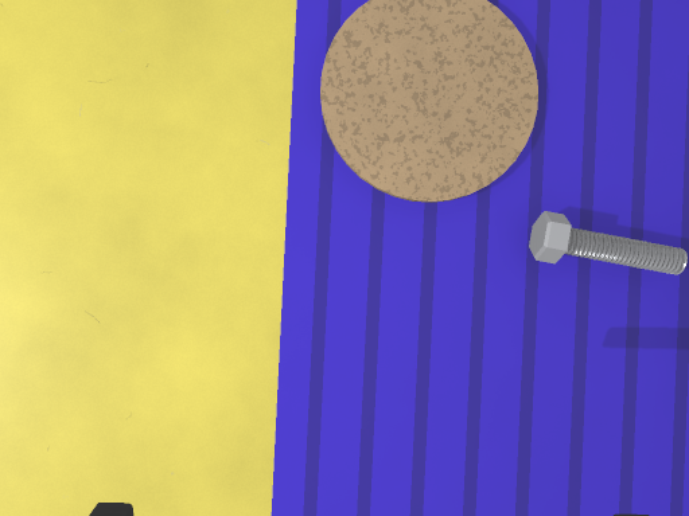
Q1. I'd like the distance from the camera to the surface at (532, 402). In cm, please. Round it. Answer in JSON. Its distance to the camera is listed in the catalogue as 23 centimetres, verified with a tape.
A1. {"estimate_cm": 23}

